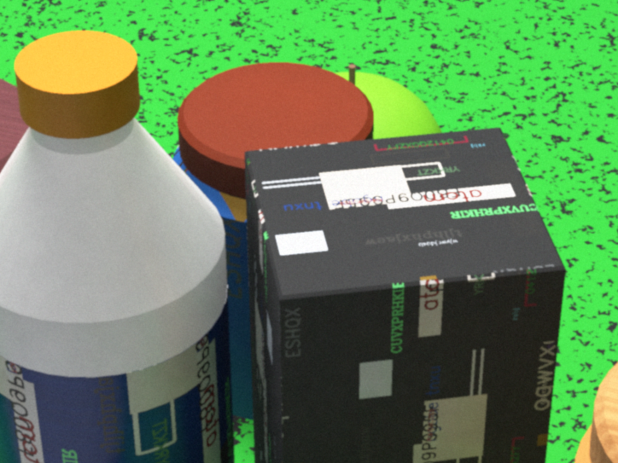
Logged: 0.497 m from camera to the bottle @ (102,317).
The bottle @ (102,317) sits 0.497 m from the camera.
